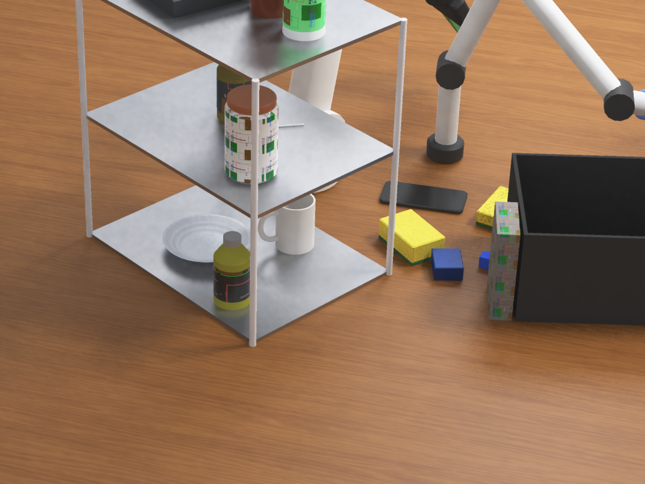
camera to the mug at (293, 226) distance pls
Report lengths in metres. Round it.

3.2

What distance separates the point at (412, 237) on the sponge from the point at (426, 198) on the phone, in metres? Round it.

0.2

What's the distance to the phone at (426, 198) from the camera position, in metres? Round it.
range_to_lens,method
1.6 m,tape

1.6

